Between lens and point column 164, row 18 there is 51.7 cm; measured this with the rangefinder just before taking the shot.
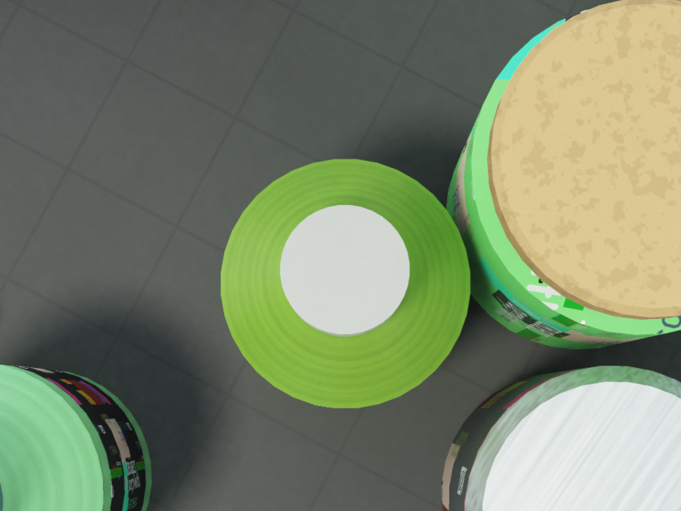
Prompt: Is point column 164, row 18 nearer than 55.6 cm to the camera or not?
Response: Yes

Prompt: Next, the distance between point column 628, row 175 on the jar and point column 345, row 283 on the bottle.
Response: Around 7.1 cm

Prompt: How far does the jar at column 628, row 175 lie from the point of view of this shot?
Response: Around 37.6 cm

